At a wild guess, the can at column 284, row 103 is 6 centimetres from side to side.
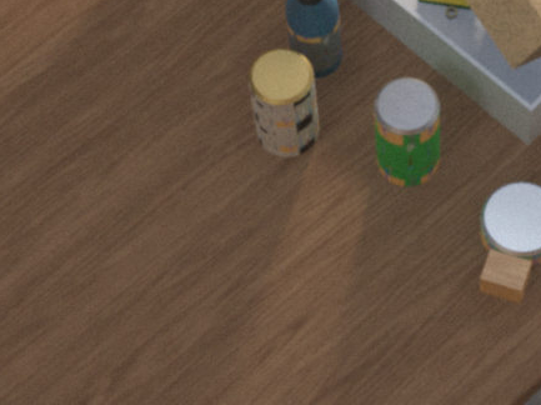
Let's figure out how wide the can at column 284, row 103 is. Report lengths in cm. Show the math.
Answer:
Depth ≈ 204.0 cm
Endpoints: (253, 106), (315, 99)
Apparent size = √((315 - 253)² + (106 - 99)²) = 62 px
Focal length ≈ 2000 px
True size = depth · apparent size / focal length = 204.0 · 62 / 2000 = 6.3 cm
